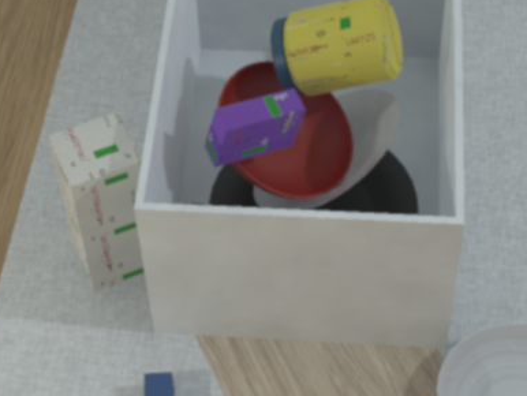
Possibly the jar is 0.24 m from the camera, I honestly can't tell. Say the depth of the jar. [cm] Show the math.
Actual size ≈ 13.1 cm
Opposite edges: (274, 58), (398, 33)
Size in the image = √((398 − 274)² + (58 − 33)²) = 126 px
Focal length ≈ 1430 px
Depth = focal length × actual size ÷ size in the image = 1430 × 13.1 ÷ 126 = 148.7 cm
